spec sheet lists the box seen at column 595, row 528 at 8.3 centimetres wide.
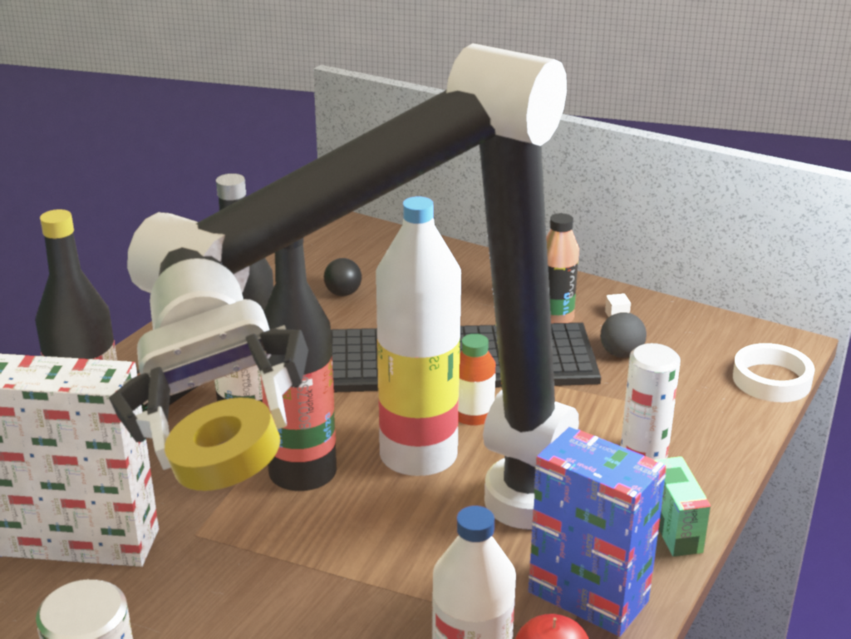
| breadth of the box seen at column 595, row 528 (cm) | 8.3 |
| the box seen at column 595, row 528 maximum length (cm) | 12.8 |
